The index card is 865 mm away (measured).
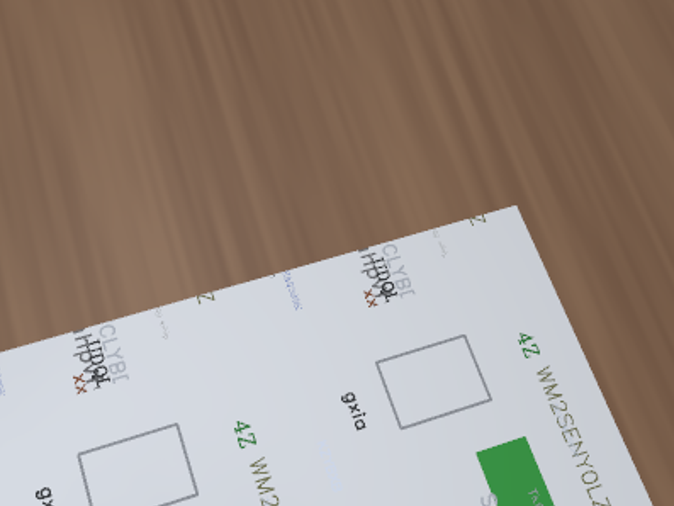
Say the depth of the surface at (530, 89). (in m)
approx. 0.195 m
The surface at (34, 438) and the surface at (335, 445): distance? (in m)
approx. 0.067 m
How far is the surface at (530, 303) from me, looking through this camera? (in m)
approx. 0.175 m
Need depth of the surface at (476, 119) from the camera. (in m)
approx. 0.188 m
